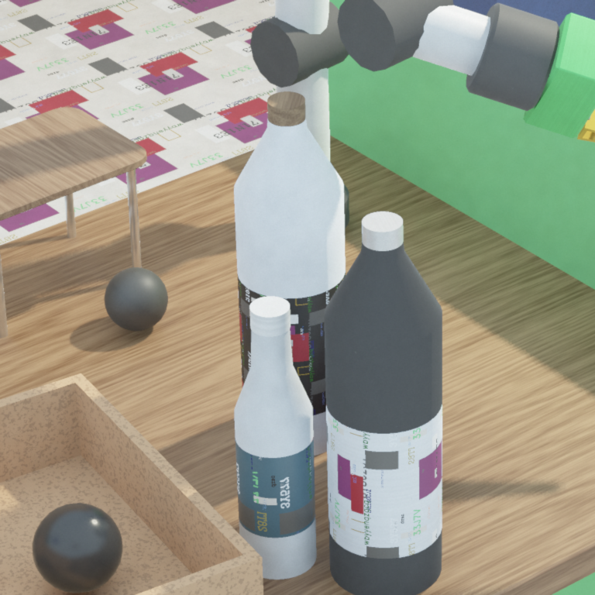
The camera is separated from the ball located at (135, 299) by 2.42 metres.
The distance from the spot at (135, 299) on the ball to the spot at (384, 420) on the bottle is 0.46 metres.
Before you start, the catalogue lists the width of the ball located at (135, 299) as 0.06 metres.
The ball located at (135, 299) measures 0.06 metres across.
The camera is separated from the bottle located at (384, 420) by 2.2 metres.
